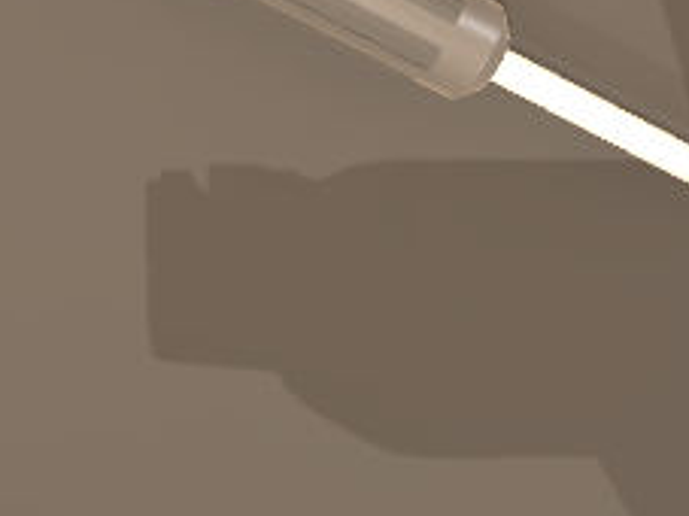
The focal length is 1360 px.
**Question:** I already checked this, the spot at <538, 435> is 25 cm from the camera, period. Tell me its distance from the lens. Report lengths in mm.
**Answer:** 250

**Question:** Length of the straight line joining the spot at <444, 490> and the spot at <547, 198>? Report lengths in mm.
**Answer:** 58

